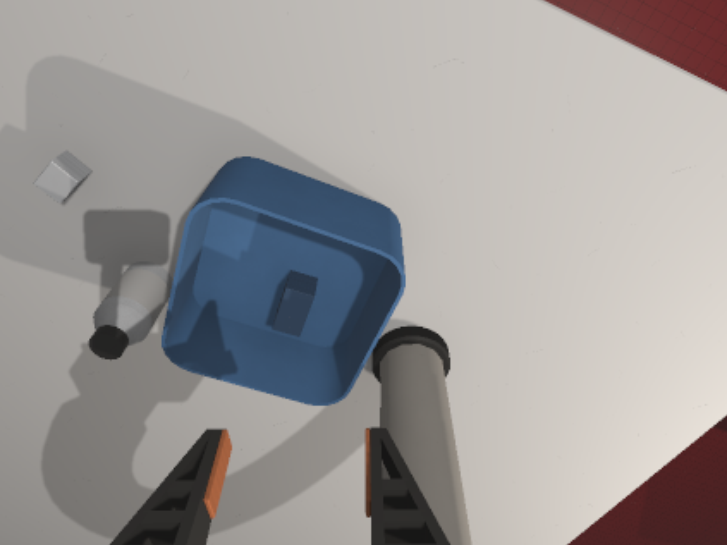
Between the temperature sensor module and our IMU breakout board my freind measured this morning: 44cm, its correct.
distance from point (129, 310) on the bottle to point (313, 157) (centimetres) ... 21.9
